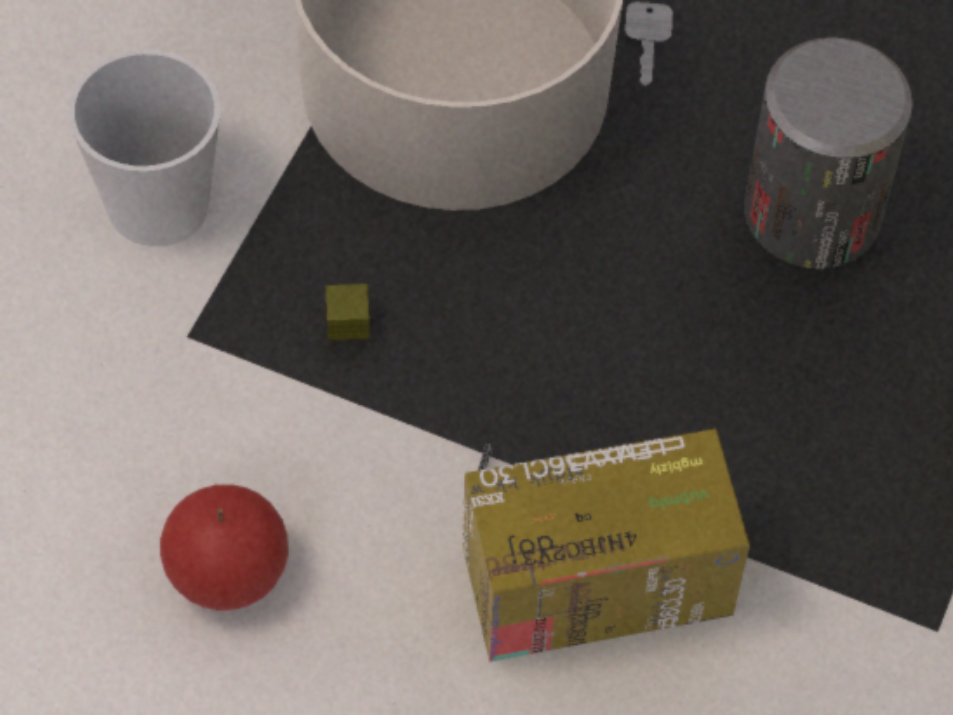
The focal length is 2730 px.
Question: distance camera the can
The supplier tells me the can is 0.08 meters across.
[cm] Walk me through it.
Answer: Real span ≈ 8.0 cm (as stated)
Opposite edges: (755, 139), (896, 167)
Span in pixels = √((896 - 755)² + (167 - 139)²) = 144 px
Distance = focal length · real span / span in pixels = 2730 · 8.0 / 144 = 151.7 cm
